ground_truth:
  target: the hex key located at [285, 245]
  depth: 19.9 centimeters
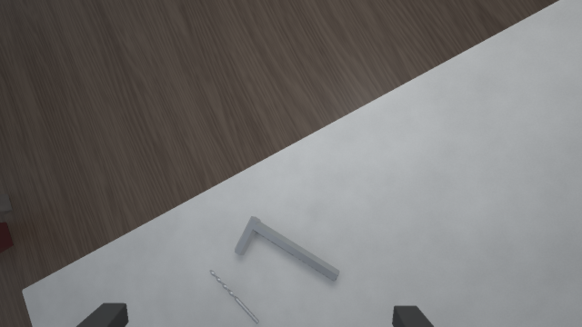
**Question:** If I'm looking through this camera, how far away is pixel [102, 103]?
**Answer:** Approx. 104.5 centimeters

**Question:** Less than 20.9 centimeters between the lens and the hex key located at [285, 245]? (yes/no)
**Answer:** Yes

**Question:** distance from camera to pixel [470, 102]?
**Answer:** Approx. 17.9 centimeters

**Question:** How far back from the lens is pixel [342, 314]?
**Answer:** Approx. 19.5 centimeters

